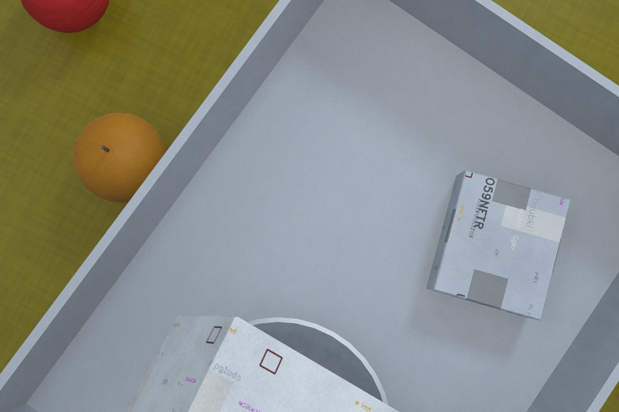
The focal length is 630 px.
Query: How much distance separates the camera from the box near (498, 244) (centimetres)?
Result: 42.5 cm.
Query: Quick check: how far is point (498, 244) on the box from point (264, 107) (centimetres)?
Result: 19.2 cm.
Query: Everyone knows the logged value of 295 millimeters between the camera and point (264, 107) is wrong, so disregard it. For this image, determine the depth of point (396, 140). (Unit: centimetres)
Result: 46.2 cm.
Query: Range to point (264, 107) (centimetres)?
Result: 46.4 cm.
